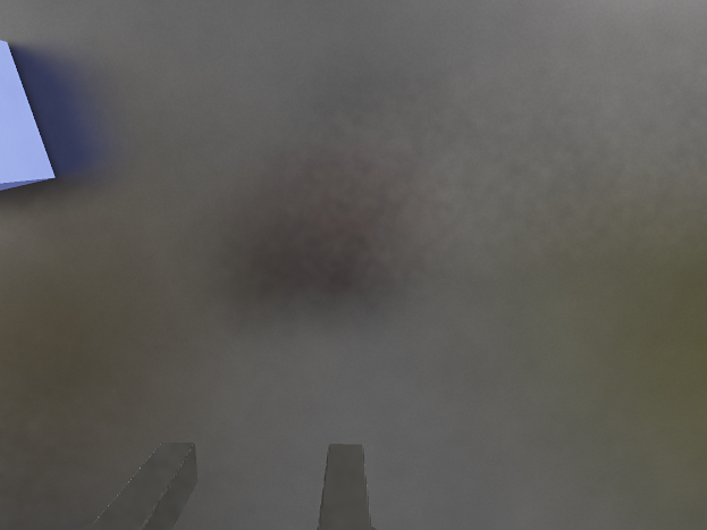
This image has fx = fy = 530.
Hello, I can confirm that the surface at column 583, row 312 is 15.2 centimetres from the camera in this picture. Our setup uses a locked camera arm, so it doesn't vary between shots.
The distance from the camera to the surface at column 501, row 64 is 13.8 centimetres.
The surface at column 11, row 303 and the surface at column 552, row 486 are 17.3 centimetres apart.
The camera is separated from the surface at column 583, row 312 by 15.2 centimetres.
